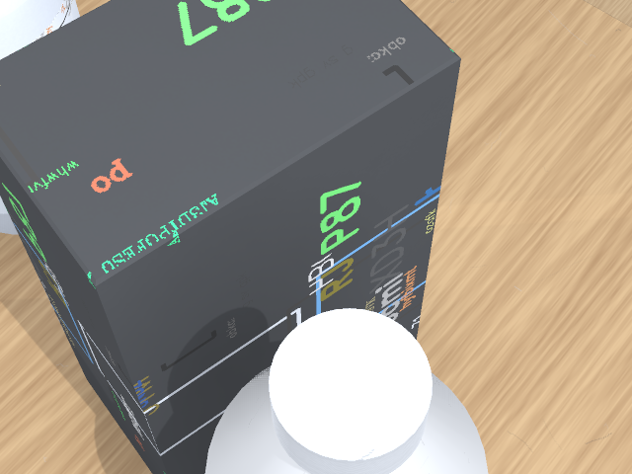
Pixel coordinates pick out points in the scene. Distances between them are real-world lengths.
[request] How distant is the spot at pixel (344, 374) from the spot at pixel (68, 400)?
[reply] 21 cm
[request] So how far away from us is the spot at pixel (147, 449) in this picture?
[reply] 34 cm
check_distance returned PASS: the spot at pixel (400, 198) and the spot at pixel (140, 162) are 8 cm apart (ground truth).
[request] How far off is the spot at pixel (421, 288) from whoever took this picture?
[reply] 36 cm
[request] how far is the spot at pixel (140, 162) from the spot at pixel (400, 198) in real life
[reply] 8 cm
